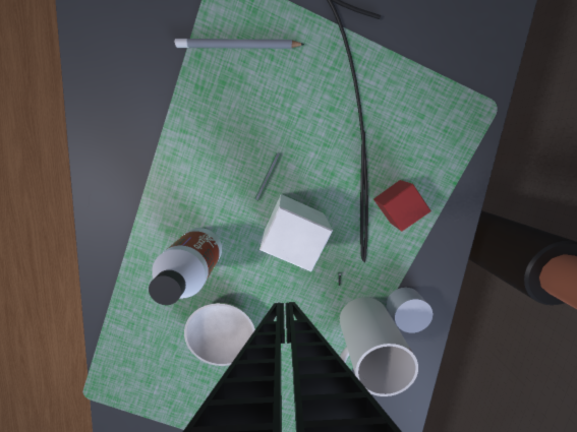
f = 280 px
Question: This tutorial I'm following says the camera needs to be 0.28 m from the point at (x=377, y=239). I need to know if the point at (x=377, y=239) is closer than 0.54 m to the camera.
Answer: Yes.

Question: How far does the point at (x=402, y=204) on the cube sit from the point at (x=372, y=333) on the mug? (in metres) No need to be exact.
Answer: 0.15

